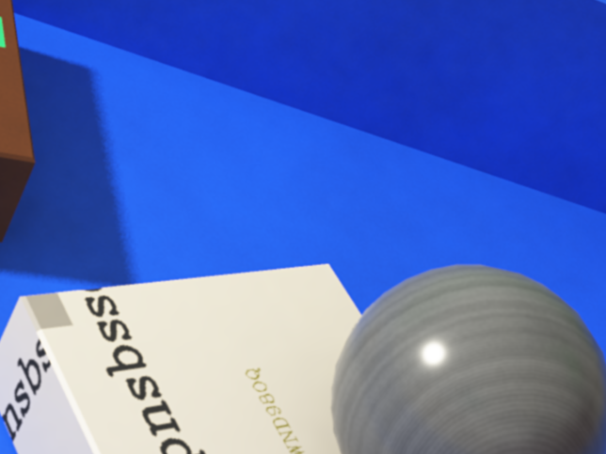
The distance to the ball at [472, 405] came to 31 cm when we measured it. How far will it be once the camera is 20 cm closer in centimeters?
11 cm.
